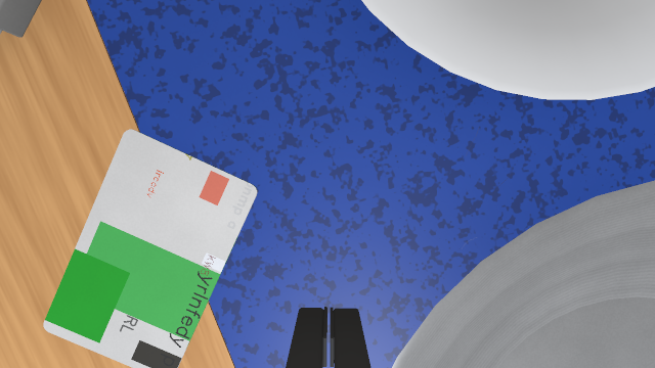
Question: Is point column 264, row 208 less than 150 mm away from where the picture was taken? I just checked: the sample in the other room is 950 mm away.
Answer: yes

